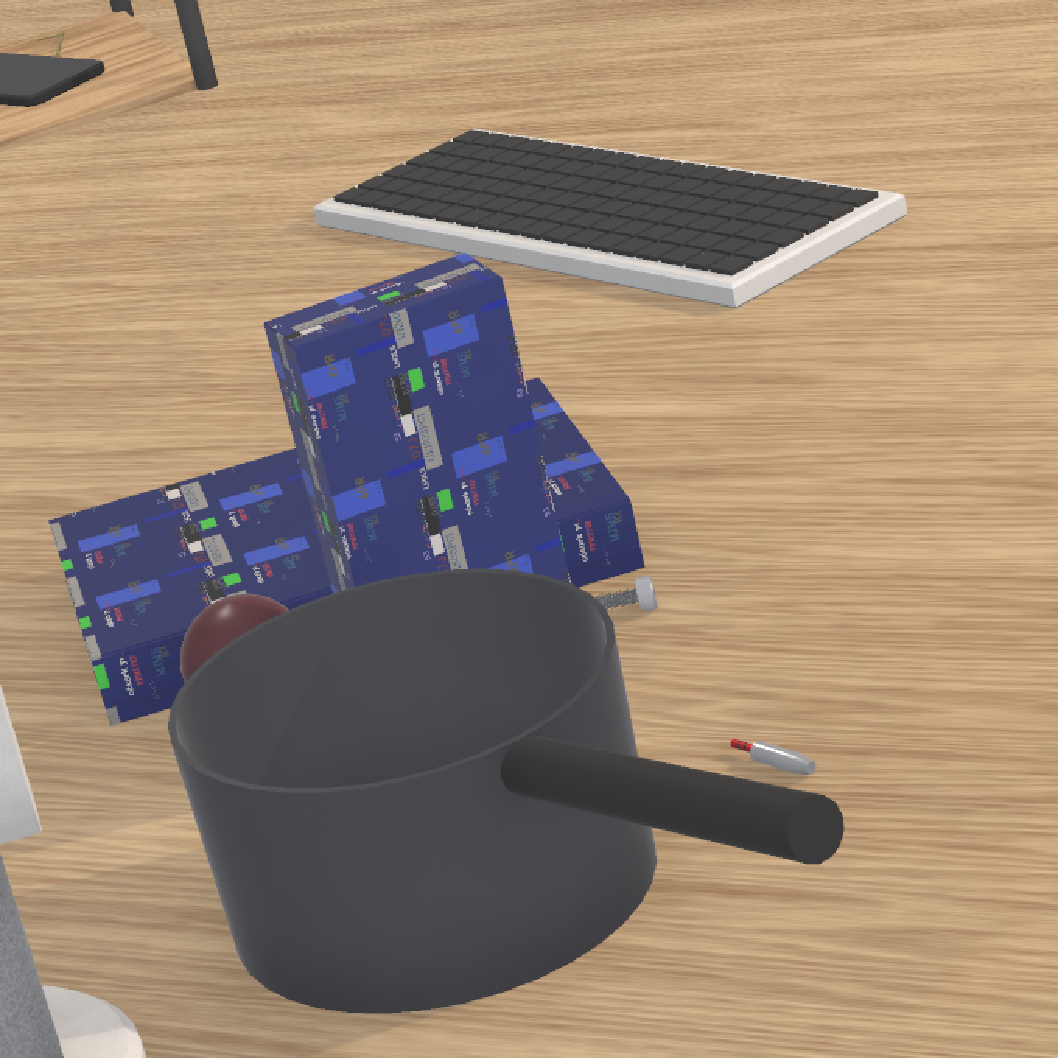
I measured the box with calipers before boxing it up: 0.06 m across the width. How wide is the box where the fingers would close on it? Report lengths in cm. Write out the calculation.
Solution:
True size = 6.0 cm (from the question)
No estimate is needed, so the answer is 6.0 cm.
